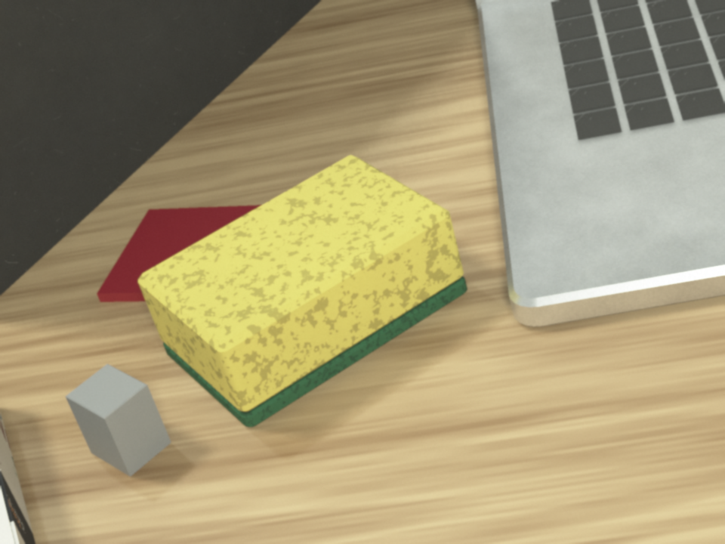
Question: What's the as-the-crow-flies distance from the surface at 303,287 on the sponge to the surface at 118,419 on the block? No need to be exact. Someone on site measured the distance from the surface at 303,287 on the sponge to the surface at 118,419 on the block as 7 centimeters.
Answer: The segment joining the surface at 303,287 on the sponge and the surface at 118,419 on the block has a length of 7 centimeters.

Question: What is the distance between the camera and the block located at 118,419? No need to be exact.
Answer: The range from the camera to the block located at 118,419 is 46 centimeters.

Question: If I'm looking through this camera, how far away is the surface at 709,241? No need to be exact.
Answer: The depth of the surface at 709,241 is 48 centimeters.

